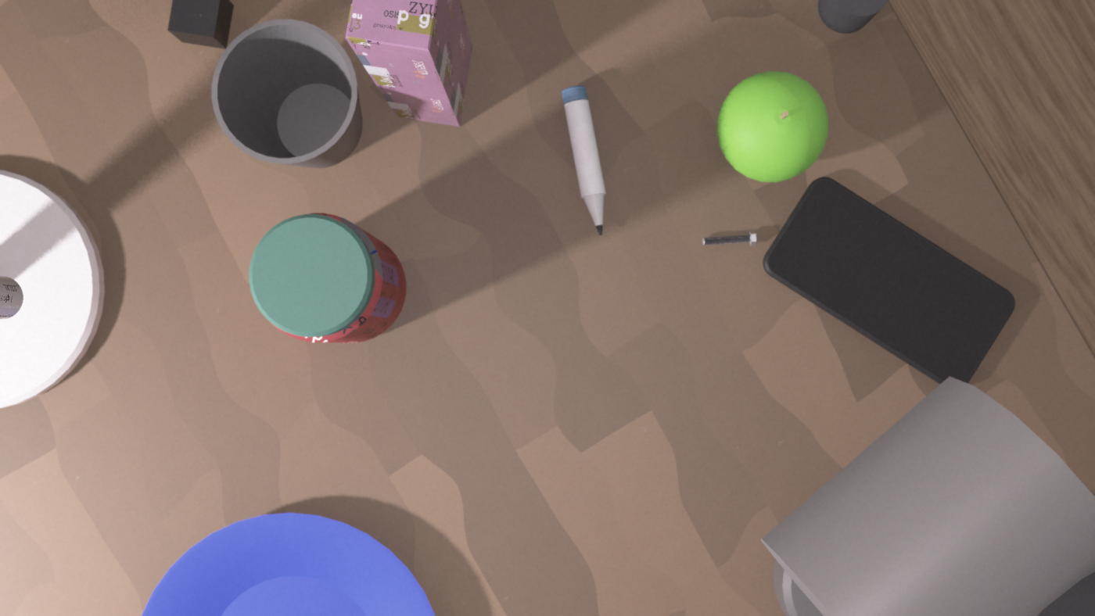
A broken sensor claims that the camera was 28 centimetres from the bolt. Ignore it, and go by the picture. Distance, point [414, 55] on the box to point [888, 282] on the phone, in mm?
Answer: around 323 millimeters
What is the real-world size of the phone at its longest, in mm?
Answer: around 142 millimeters
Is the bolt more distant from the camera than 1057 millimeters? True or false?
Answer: false
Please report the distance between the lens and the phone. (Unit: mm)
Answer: around 695 millimeters
